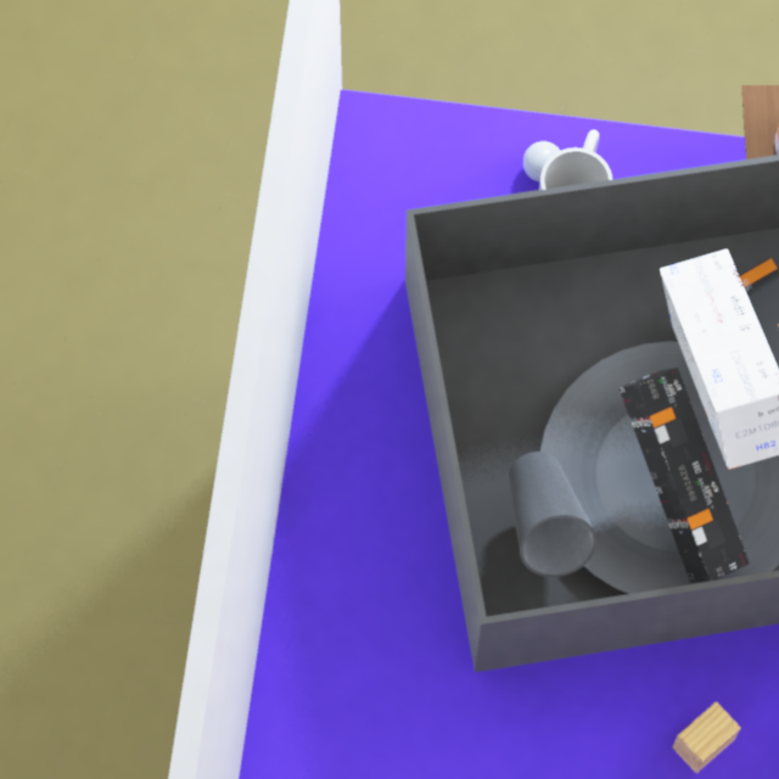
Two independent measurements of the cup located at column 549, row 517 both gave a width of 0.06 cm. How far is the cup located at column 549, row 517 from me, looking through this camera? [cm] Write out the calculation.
0.06 cm can't be right, so I'll go by the picture.
Actual size ≈ 6.2 cm
Edges: (516, 529), (577, 499)
Size in pixels = √((577 - 516)² + (529 - 499)²) = 68 px
Focal length ≈ 2820 px
Depth = focal length · actual size / size in pixels = 2820 · 6.2 / 68 = 257.1 cm
